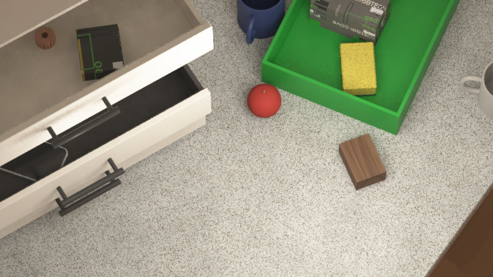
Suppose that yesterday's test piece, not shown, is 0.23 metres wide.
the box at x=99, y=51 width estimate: 0.07 metres
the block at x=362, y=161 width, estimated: 0.06 metres
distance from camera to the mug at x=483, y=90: 3.78 metres
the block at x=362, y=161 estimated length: 0.09 metres
